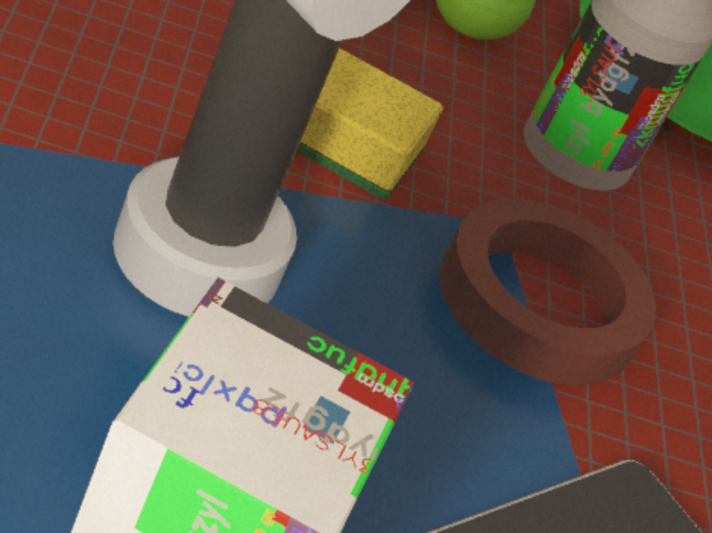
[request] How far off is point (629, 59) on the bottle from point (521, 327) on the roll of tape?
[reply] It comes to 18.1 centimetres.
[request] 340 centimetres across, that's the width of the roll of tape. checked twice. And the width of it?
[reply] I think there's been a mix-up: it looks like 10.6 centimetres, not 340 centimetres.
